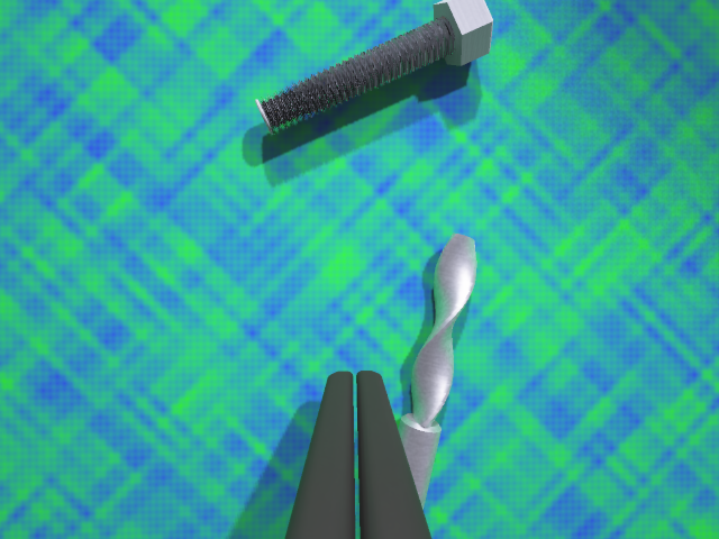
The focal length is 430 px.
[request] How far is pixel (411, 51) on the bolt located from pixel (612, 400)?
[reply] Somewhere around 0.114 meters.
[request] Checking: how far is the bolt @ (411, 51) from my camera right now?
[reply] I'd estimate 0.111 meters.
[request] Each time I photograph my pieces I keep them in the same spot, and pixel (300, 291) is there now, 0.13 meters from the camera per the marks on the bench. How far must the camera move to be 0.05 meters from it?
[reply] That would be 0.08 meters.
